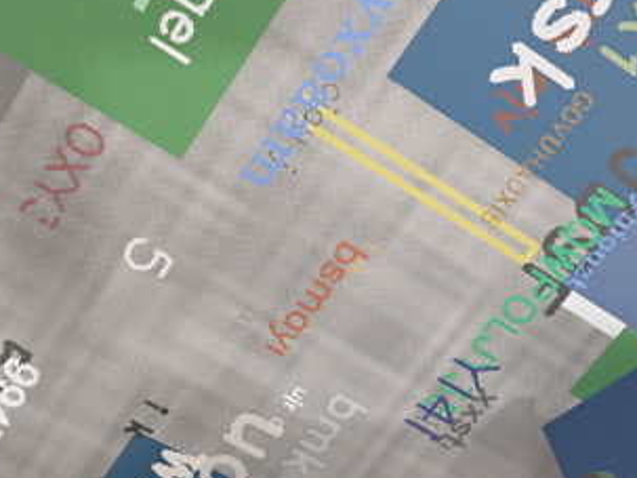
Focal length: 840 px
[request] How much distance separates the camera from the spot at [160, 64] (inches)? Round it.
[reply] Approx. 6 in
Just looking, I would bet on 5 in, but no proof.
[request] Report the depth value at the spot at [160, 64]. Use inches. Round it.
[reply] Approx. 6 in
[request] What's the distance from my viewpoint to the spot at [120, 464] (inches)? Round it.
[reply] Approx. 7 in
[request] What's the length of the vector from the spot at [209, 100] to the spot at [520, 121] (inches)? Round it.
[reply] Approx. 2 in
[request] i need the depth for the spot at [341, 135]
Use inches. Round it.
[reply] Approx. 6 in
